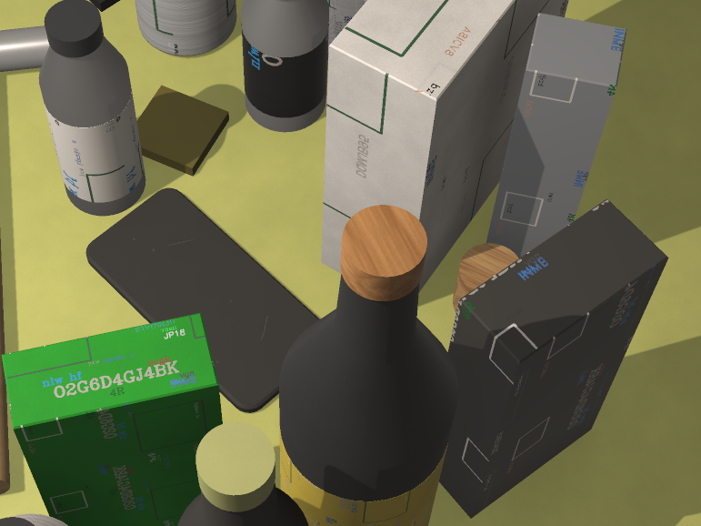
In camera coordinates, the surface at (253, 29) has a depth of 82 cm.
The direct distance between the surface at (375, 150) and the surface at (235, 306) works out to 15 cm.
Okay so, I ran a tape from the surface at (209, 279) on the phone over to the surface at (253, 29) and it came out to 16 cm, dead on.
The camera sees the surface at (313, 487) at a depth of 65 cm.
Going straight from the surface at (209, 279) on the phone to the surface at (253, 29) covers 16 cm.
